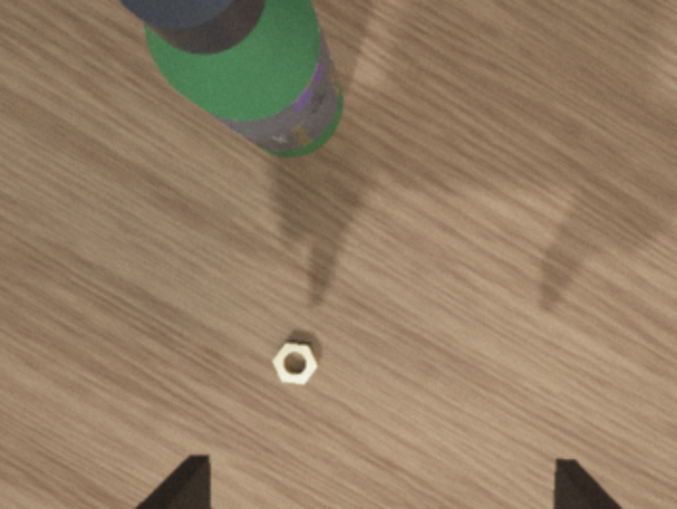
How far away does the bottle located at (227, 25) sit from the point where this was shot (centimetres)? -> 10 cm
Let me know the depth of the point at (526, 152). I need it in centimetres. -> 19 cm
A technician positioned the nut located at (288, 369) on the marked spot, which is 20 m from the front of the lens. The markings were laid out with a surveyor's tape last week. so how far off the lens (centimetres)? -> Roughly 20 cm. The 20 m figure must have the wrong number or unit.
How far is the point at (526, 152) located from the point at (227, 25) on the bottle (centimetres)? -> 13 cm
